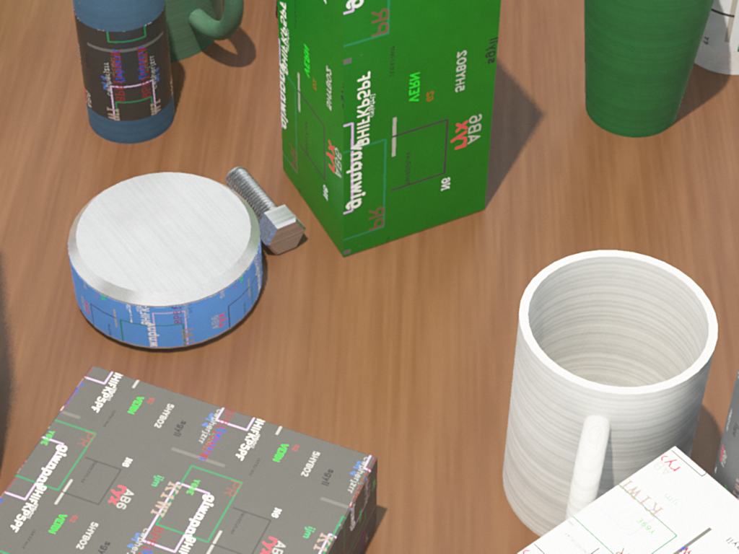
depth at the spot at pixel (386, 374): 76 cm.
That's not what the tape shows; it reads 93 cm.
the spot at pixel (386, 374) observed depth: 93 cm.
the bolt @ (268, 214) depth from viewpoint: 98 cm.
